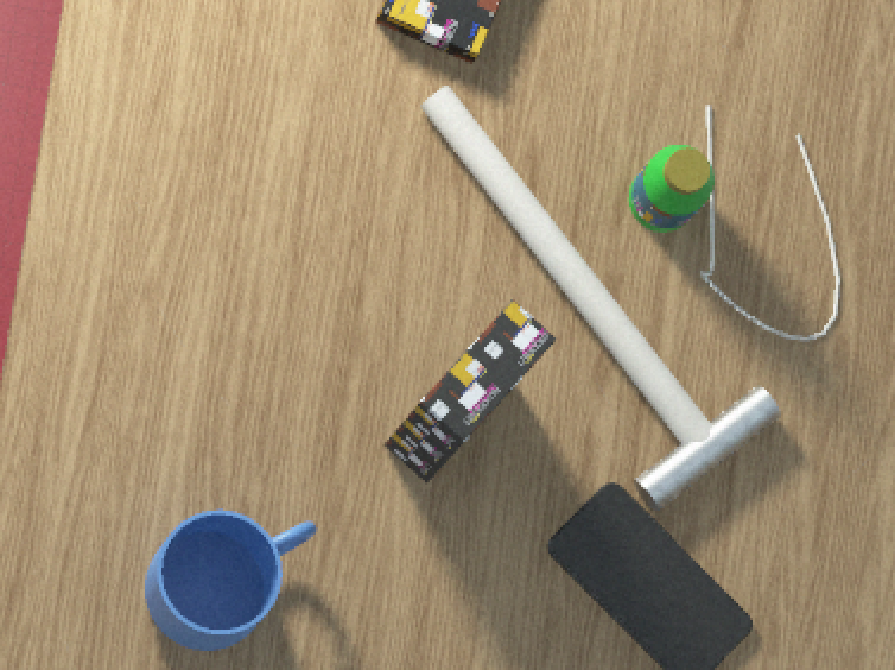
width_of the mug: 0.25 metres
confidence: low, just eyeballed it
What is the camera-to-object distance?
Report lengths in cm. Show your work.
Physical span ≈ 8.4 cm
Edges: (167, 538), (274, 600)
Span in pixels = sqrt((274 - 167)^2 + (600 - 538)^2) = 124 px
Focal length ≈ 7170 px
Distance from the camera = focal length * physical span / span in pixels = 7170 * 8.4 / 124 = 485.7 cm
